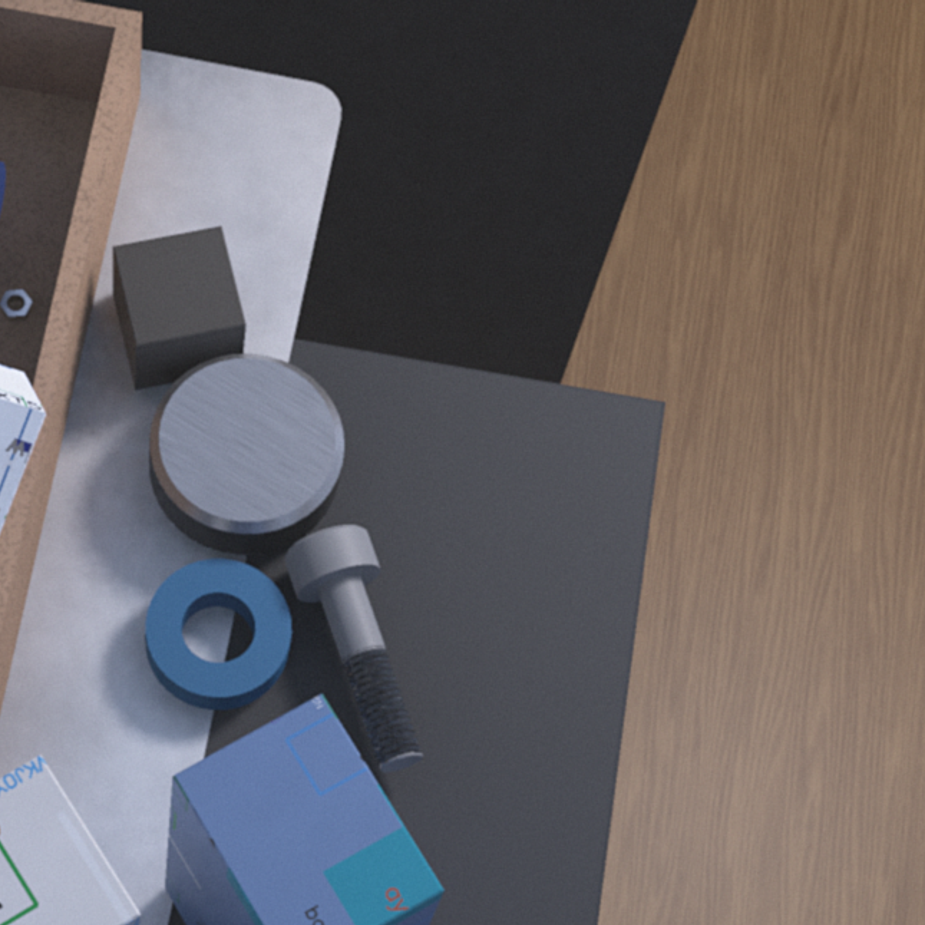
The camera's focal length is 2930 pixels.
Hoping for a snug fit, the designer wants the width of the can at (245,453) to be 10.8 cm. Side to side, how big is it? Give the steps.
Depth ≈ 127.3 cm
Endpoints: (149, 454), (343, 454)
Span in pixels = 343 - 149 = 194 px
Actual span = depth · span in pixels / focal length = 127.3 · 194 / 2930 = 8.4 cm
